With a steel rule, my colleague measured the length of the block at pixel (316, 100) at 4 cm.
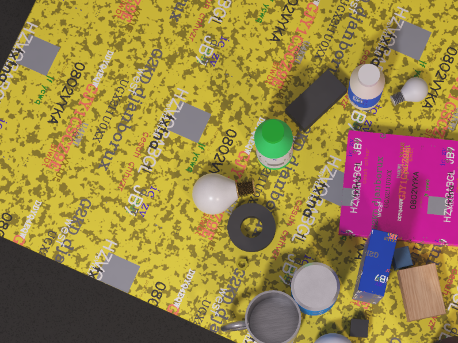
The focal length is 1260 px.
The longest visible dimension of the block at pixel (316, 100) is 4 cm.
